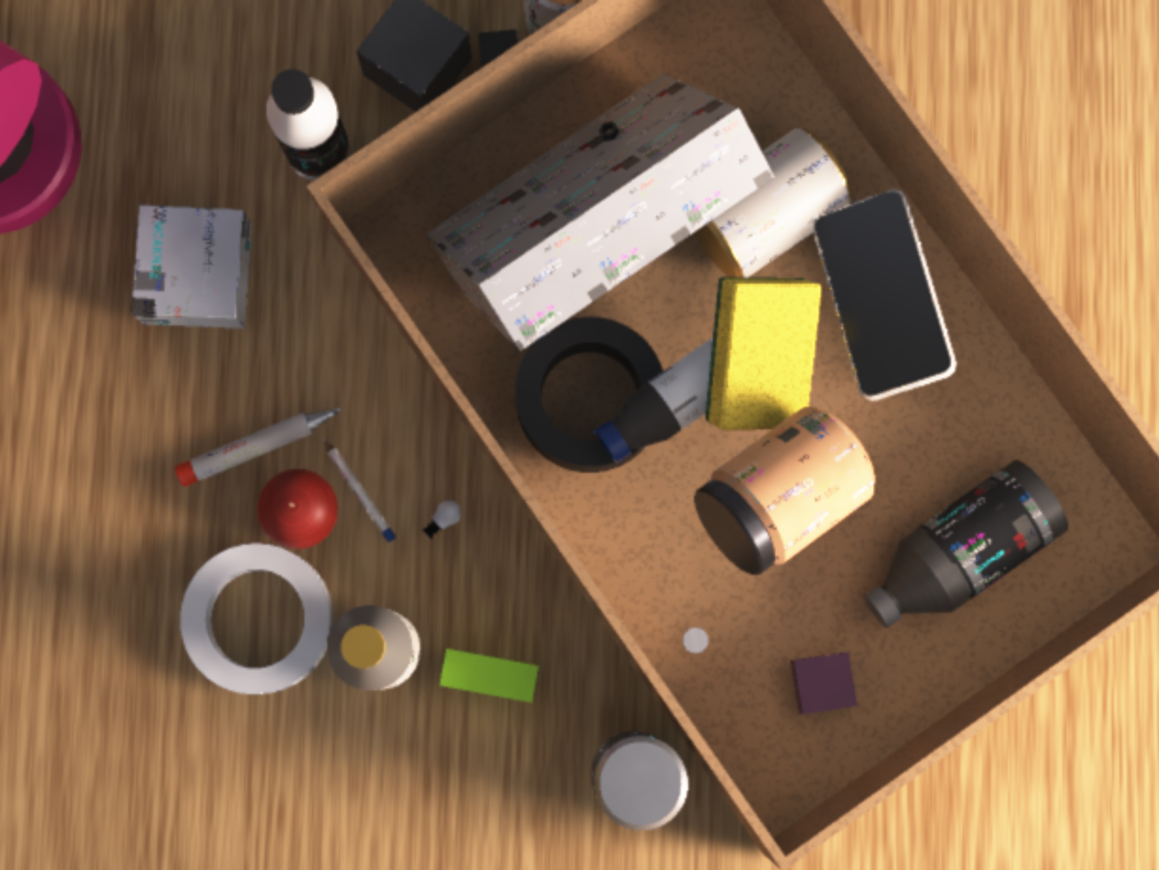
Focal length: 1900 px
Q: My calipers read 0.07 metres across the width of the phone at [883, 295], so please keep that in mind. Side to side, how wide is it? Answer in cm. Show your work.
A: Actual span = 7.0 cm, as given
There's nothing to calculate: the width is 7.0 cm.
